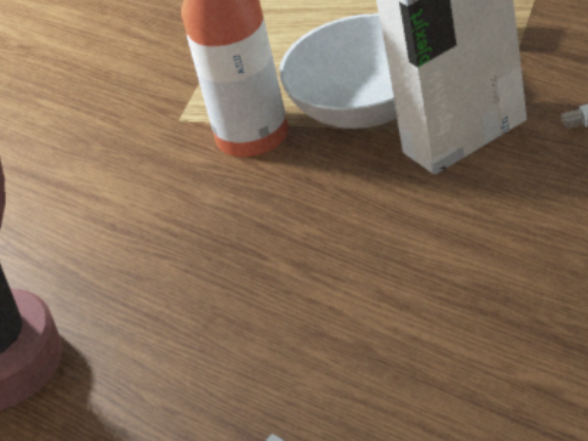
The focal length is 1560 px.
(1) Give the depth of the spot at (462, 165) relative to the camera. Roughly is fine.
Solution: Depth: 122 cm.
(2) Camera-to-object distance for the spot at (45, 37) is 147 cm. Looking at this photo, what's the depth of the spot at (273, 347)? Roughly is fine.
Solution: Depth: 110 cm.
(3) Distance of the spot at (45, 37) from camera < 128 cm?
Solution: No.
